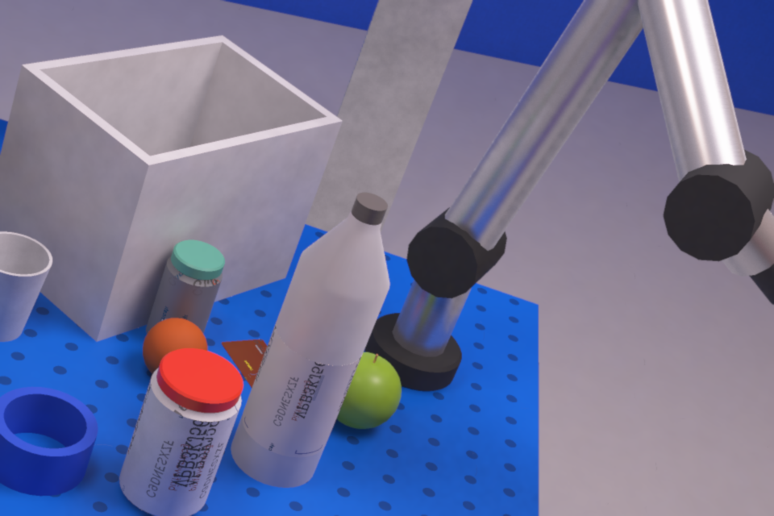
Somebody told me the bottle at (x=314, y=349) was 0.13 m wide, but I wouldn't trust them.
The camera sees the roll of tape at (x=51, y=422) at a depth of 1.44 m.
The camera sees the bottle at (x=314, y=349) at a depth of 1.41 m.
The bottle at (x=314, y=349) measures 0.09 m across.
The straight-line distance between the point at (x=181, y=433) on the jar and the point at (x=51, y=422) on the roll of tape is 0.16 m.
